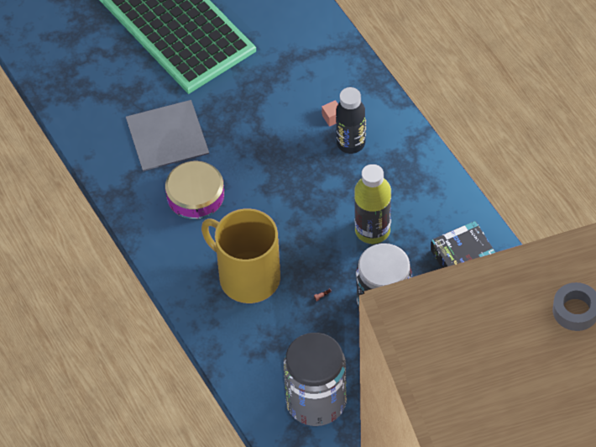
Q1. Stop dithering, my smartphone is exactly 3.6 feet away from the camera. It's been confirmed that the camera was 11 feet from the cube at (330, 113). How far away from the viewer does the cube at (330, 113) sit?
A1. 11 feet.

